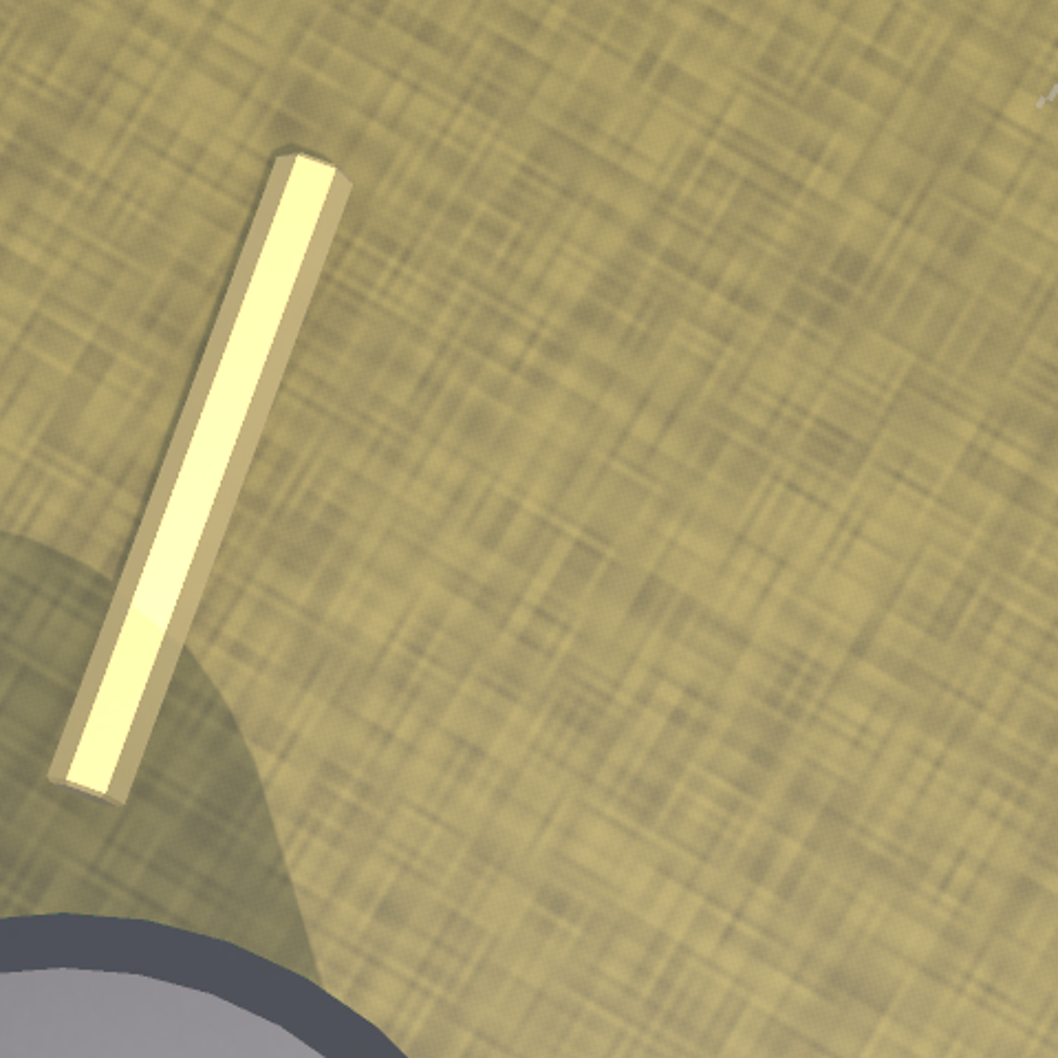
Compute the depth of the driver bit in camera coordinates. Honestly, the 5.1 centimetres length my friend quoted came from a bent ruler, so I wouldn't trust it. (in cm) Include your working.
Real size ≈ 6.4 cm
Endpoints: (82, 797), (320, 159)
Apparent size = √((320 - 82)² + (797 - 159)²) = 681 px
Focal length ≈ 4650 px
Distance from the camera = focal length · real size / apparent size = 4650 · 6.4 / 681 = 43.7 cm
